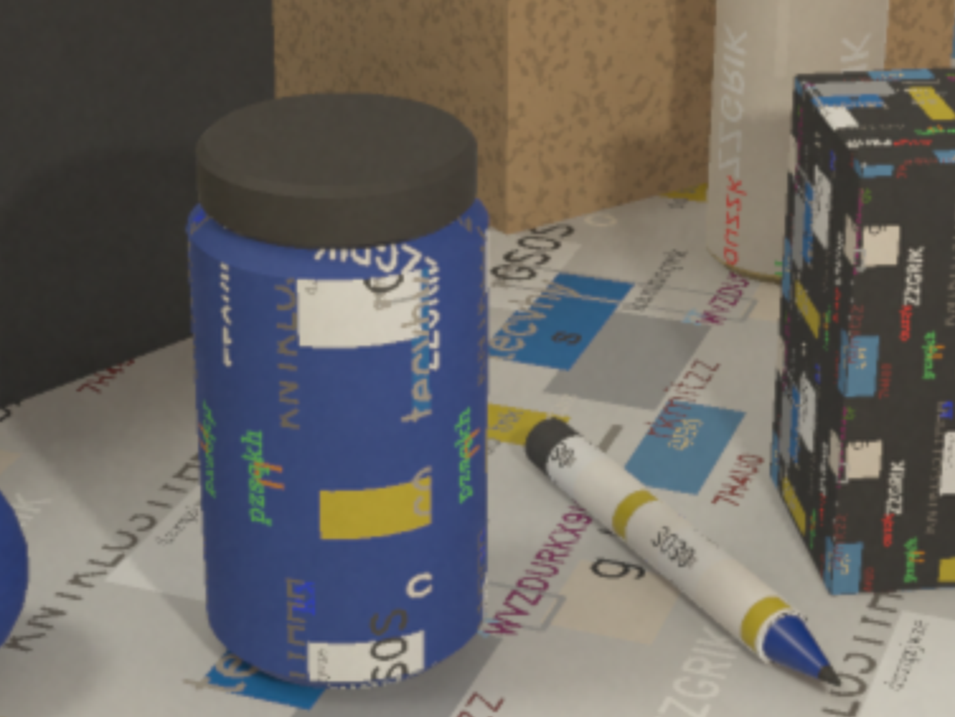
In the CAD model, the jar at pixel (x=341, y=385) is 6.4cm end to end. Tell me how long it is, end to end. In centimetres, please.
6.4 centimetres
